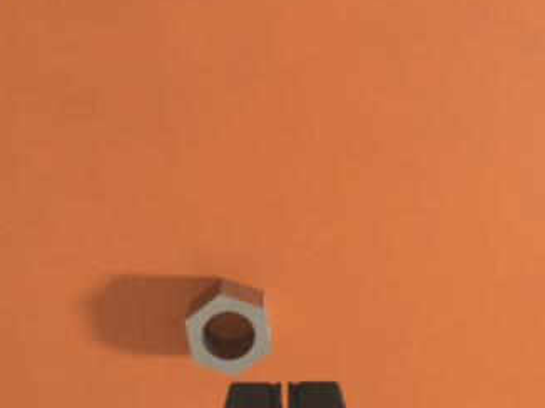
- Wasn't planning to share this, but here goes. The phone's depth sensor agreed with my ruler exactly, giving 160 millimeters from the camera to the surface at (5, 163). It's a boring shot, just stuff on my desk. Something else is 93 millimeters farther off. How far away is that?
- 253 millimeters.
